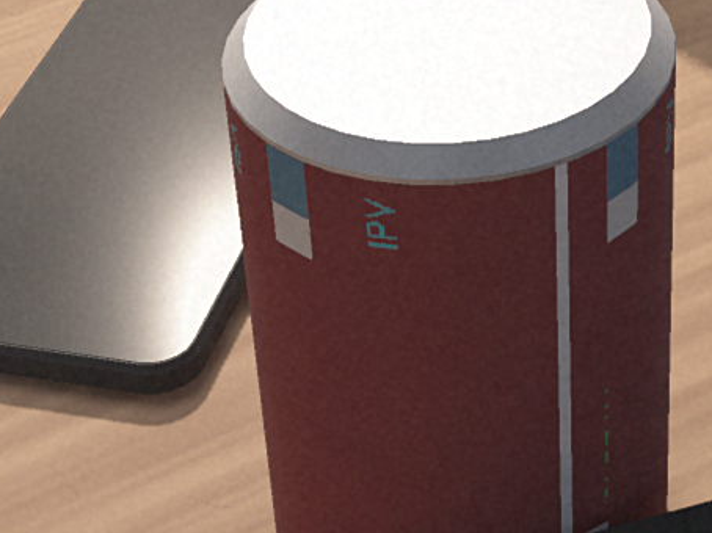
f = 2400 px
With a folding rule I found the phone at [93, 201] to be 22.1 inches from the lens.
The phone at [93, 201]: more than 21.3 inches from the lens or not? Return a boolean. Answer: true
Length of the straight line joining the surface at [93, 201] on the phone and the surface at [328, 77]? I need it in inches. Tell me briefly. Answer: I get 6.8 inches.
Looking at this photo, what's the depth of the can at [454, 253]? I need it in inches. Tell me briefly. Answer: Depth: 15.4 inches.
